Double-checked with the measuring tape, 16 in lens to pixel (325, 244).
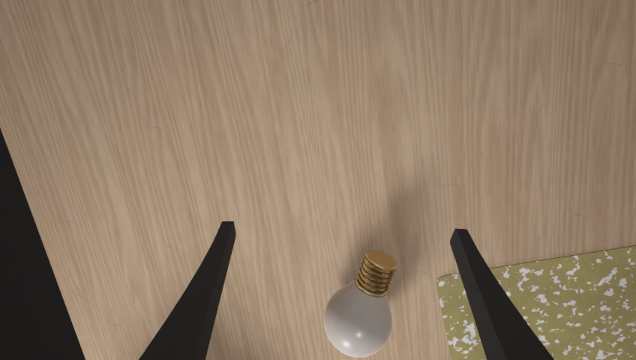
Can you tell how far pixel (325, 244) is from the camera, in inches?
16 in
